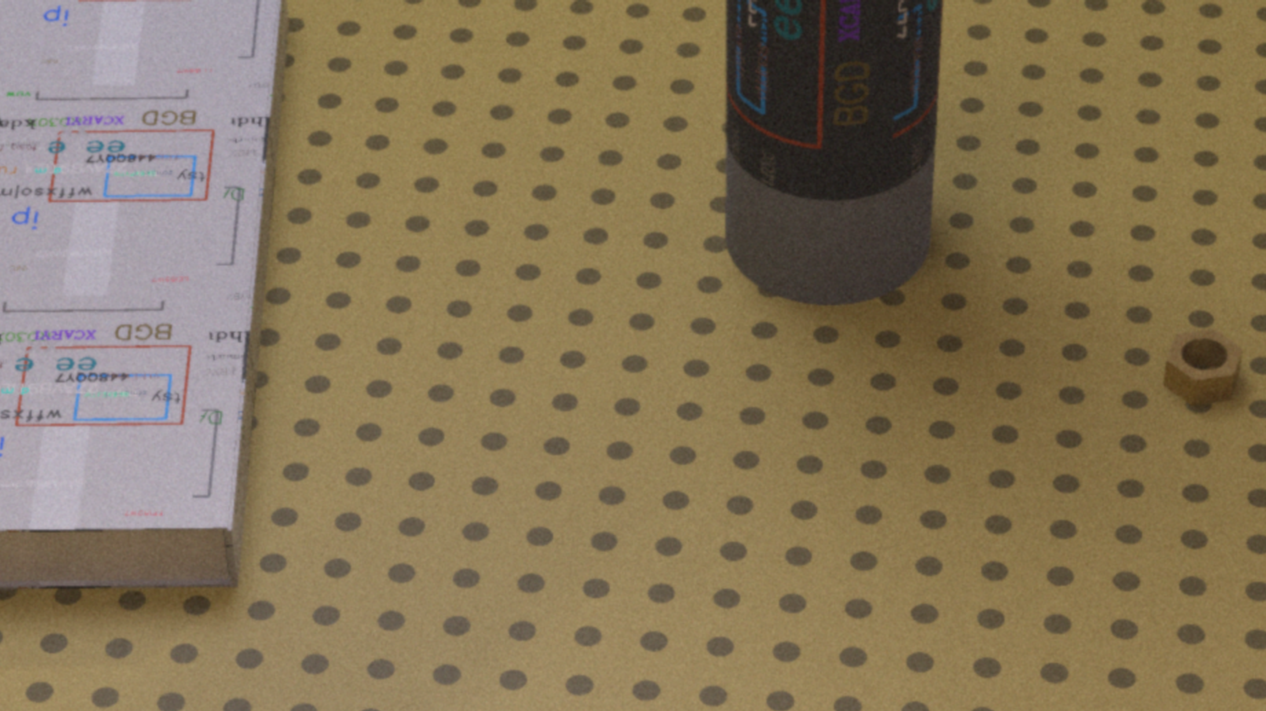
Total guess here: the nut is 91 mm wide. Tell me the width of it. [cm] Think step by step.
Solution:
Depth ≈ 114.9 cm
Endpoints: (1165, 363), (1239, 371)
Size in pixels = √((1239 - 1165)² + (371 - 363)²) = 74 px
Focal length ≈ 4120 px
True size = depth · size in pixels / focal length = 114.9 · 74 / 4120 = 2.1 cm
